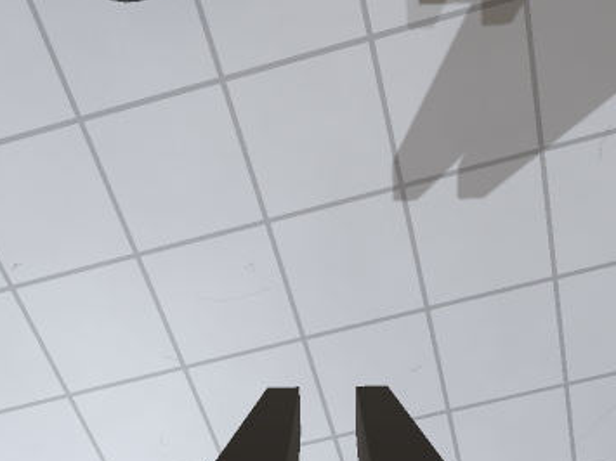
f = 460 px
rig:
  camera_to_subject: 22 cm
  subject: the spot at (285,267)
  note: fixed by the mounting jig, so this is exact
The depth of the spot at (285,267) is 22 cm.
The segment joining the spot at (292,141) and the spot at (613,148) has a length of 14 cm.
